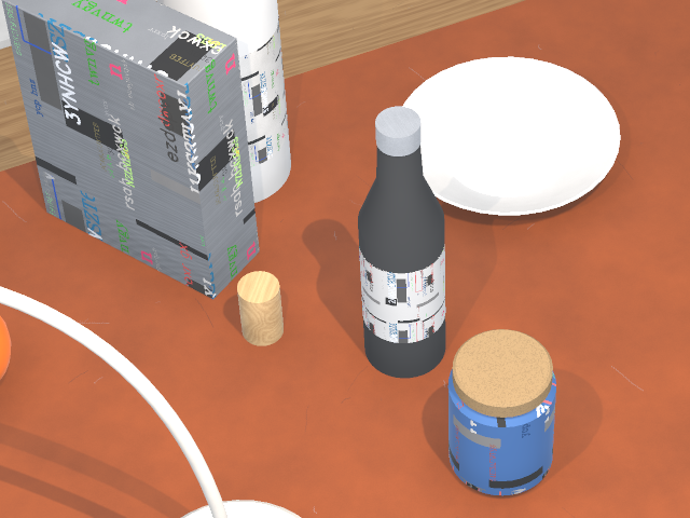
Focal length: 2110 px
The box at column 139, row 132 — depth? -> 150 cm
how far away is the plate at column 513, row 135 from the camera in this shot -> 170 cm
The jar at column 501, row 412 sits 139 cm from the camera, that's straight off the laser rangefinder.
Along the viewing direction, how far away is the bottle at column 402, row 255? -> 144 cm
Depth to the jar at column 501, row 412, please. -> 139 cm
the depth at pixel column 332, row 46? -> 270 cm
